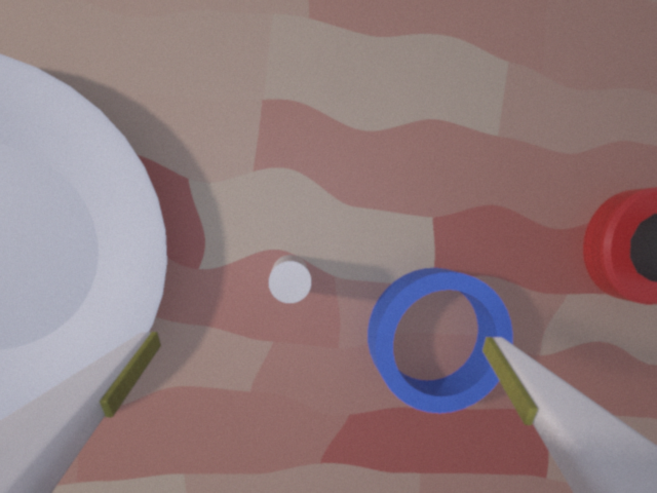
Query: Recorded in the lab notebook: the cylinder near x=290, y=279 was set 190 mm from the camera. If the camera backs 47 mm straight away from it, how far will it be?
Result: 237 mm
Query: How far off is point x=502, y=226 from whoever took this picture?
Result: 245 mm
